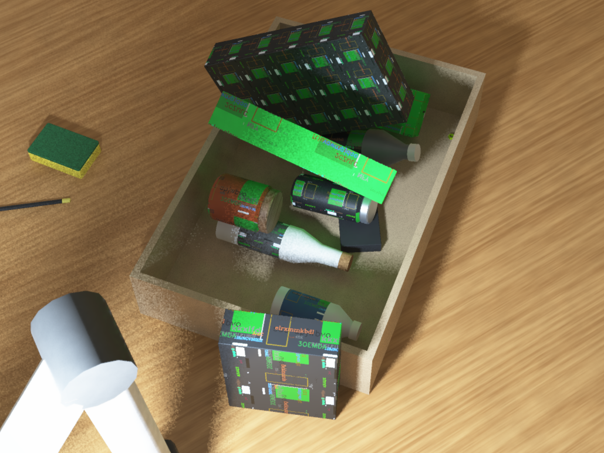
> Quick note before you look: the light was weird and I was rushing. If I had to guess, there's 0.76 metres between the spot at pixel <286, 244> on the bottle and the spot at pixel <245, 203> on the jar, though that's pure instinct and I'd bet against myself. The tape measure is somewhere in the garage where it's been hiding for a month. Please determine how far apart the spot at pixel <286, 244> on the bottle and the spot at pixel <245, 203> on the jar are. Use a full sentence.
Measured point to point, the spot at pixel <286, 244> on the bottle and the spot at pixel <245, 203> on the jar are 0.107 metres apart.
